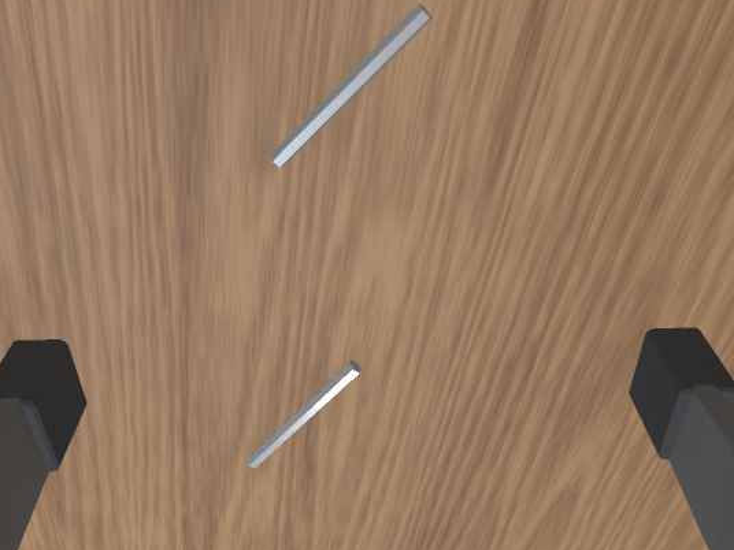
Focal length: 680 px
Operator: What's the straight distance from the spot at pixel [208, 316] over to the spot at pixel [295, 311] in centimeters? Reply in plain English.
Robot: Around 2.5 centimeters.
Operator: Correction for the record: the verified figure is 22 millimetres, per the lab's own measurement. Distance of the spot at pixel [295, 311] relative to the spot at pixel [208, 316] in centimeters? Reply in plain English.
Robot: That's given as 2.2 centimeters.
